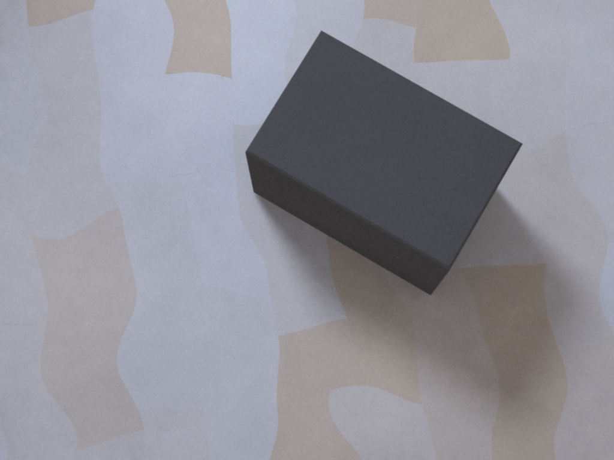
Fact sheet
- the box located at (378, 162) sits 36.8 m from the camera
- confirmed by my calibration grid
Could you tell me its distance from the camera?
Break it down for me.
36.8 m can't be right, so I'll go by the picture.
Actual span ≈ 7.4 cm
Edge pixels: (276, 102), (478, 220)
Span in pixels = √((478 − 276)² + (220 − 102)²) = 234 px
Focal length ≈ 1160 px
Distance from the camera = focal length × actual span / span in pixels = 1160 × 7.4 / 234 = 36.7 cm
